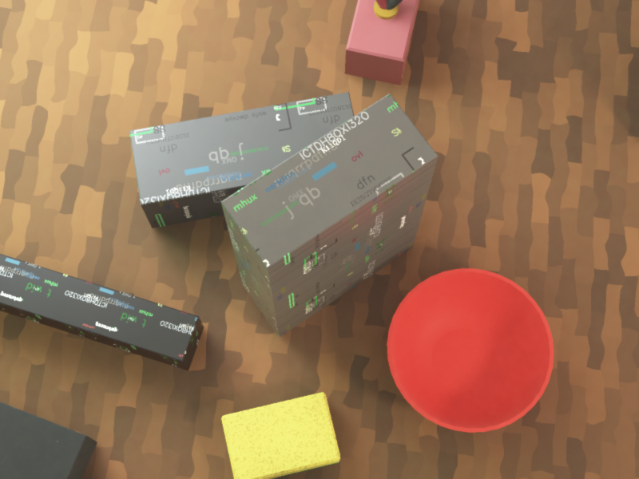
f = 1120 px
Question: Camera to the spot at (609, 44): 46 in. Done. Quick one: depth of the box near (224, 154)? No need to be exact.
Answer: About 41 in

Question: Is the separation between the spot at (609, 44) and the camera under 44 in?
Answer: No

